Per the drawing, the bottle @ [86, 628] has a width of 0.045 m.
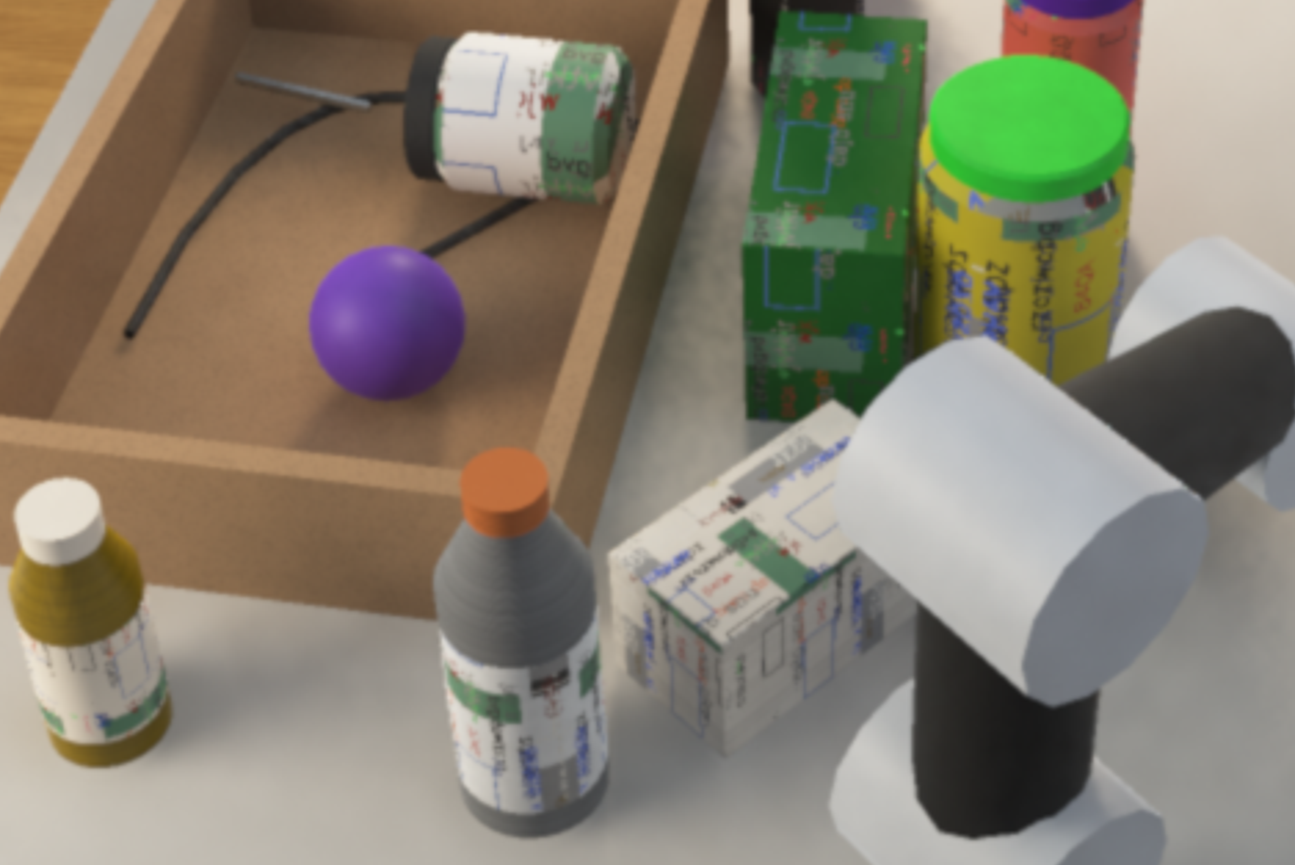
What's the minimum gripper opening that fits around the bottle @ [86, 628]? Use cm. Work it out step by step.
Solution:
Actual size: about 4.5 cm (as stated)
So the width is 4.5 cm.
